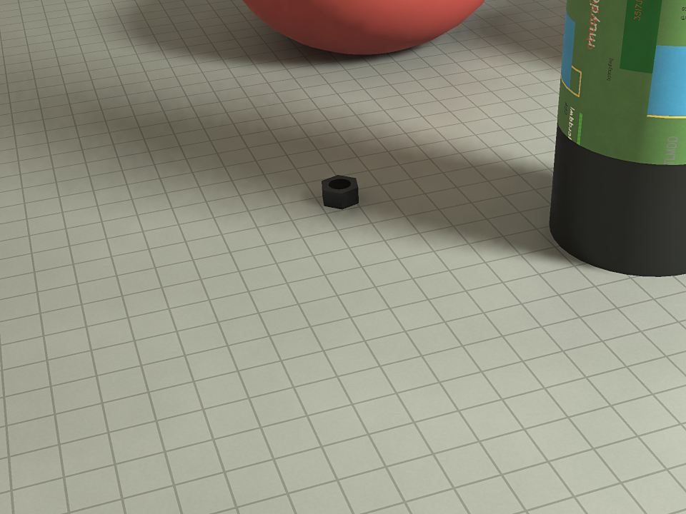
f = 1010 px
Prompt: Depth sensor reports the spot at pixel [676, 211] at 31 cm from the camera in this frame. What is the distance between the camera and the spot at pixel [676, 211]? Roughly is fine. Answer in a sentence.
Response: The camera is 31 cm from the spot at pixel [676, 211].

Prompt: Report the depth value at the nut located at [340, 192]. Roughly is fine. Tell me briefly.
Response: Depth: 36 cm.

